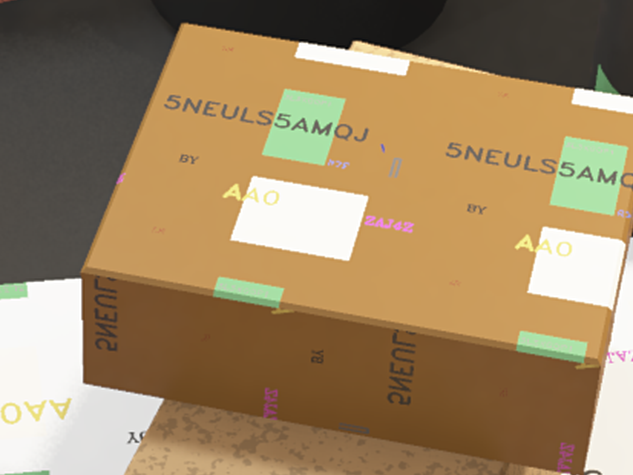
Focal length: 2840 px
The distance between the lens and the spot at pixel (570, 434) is 47.9cm.
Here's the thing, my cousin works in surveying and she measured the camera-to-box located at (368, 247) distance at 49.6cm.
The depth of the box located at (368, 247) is 49.6cm.
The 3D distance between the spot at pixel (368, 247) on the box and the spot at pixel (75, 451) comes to 11.7cm.
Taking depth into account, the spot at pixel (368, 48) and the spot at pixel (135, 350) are 11.2cm apart.
